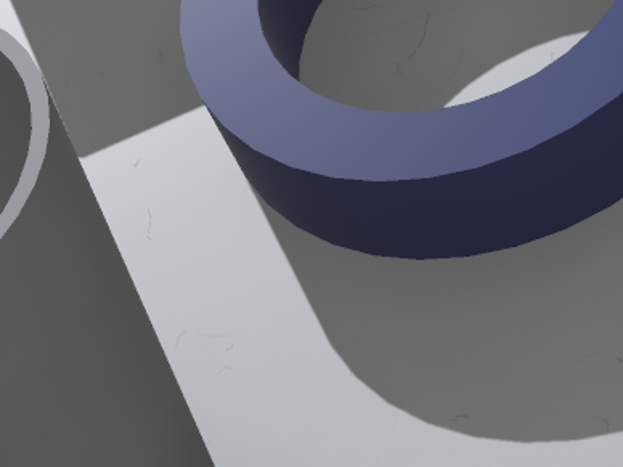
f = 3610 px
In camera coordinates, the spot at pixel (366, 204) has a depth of 656 millimeters.
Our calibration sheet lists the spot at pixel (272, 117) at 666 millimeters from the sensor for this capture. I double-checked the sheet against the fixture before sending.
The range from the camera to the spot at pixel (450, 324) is 654 millimeters.
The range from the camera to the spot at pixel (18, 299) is 562 millimeters.
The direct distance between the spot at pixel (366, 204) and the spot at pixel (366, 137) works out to 12 millimeters.
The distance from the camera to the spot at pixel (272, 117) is 666 millimeters.
